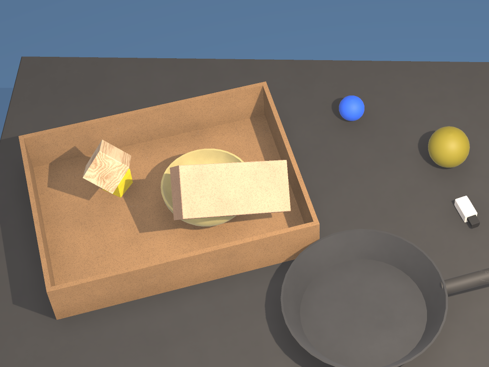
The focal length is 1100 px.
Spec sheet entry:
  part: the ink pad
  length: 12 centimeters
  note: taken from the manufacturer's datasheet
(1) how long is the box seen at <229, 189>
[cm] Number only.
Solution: 18
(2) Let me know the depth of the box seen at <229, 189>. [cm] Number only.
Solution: 161
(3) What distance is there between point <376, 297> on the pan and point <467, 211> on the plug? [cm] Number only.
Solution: 21
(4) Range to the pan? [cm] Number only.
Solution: 162
